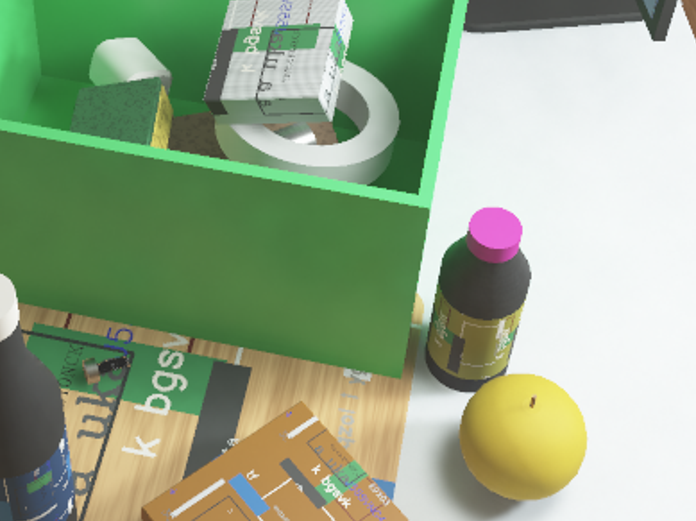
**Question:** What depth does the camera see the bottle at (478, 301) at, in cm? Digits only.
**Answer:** 88

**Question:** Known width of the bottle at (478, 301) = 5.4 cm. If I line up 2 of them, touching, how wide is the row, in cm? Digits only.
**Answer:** 10.8

